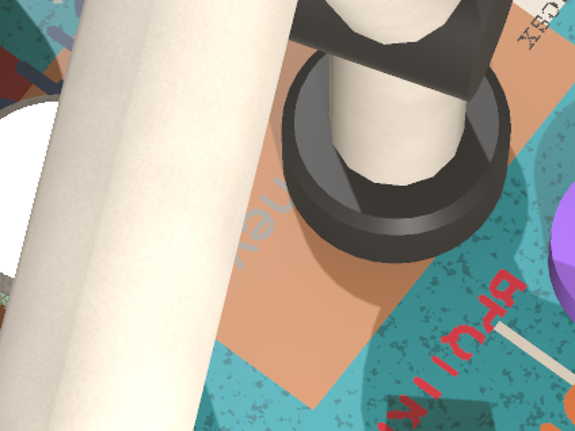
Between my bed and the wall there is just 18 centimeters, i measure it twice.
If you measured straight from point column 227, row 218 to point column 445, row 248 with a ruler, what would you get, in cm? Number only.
54
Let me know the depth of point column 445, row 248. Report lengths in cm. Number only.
144
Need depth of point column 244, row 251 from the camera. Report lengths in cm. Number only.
145
